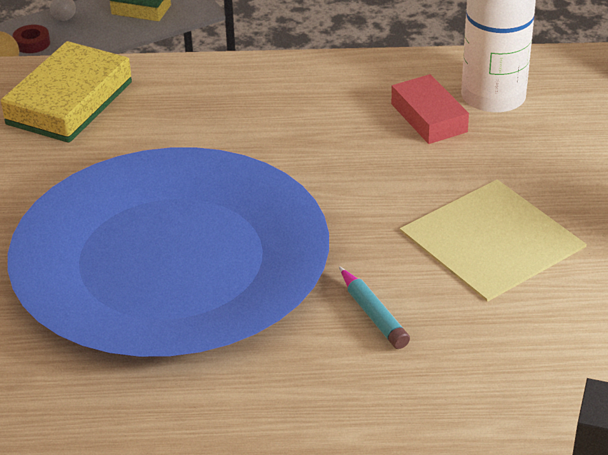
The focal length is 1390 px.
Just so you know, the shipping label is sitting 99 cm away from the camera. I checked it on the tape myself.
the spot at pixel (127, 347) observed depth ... 103 cm
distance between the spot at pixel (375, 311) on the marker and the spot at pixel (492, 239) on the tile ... 14 cm
